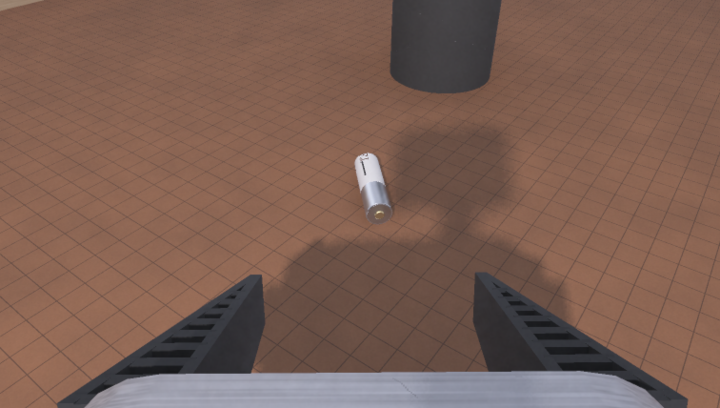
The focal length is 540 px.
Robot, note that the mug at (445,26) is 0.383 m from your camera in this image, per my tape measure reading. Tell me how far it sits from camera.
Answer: 0.383 m
